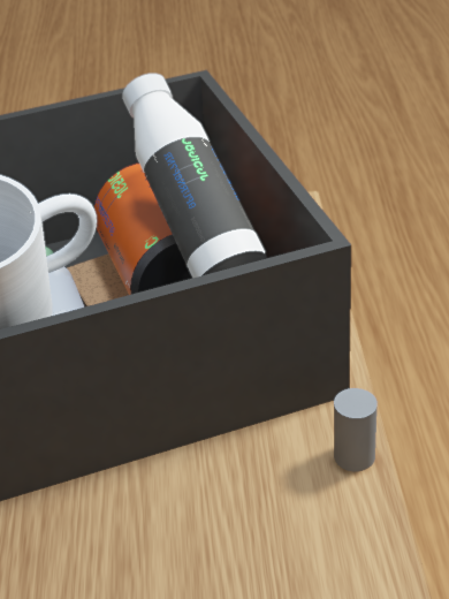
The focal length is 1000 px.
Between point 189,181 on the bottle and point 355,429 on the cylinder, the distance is 176 mm.
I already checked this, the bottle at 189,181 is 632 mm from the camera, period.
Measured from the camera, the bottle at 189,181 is 632 mm away.
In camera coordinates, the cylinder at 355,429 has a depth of 612 mm.
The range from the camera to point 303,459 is 647 mm.
